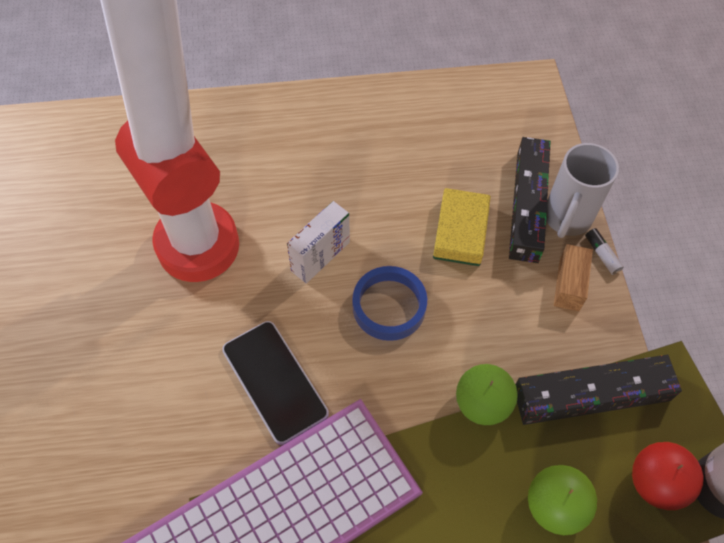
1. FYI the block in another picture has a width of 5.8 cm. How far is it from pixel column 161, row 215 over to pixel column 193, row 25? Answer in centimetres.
roughly 150.5 cm
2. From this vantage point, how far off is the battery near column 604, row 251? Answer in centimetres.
Roughly 99.9 cm from the viewpoint.
